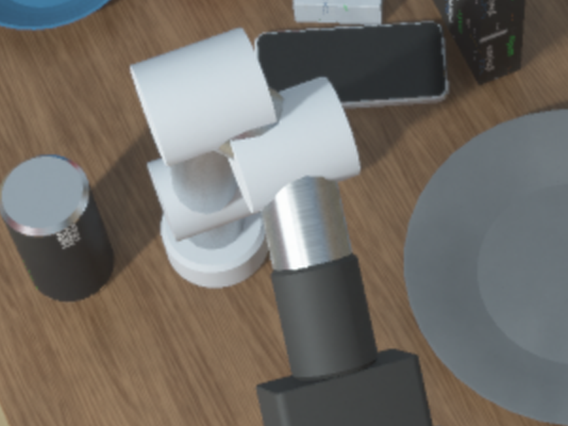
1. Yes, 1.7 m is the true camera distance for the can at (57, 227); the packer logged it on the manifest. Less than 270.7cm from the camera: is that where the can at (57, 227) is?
Yep.
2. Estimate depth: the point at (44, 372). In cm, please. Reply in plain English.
The depth of the point at (44, 372) is 180.7cm.
